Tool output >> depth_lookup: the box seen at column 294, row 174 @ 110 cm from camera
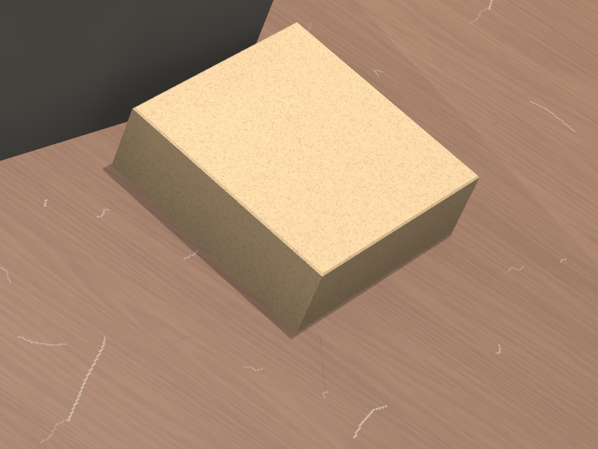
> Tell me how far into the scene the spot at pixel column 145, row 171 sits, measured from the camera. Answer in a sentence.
The camera depth at the spot at pixel column 145, row 171 is 110.9 cm.
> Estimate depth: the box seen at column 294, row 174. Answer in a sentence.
The box seen at column 294, row 174 has a depth from the camera of 110 cm.
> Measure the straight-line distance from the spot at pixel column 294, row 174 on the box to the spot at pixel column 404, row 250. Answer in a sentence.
The Euclidean distance from the spot at pixel column 294, row 174 on the box to the spot at pixel column 404, row 250 measures 5.9 cm.
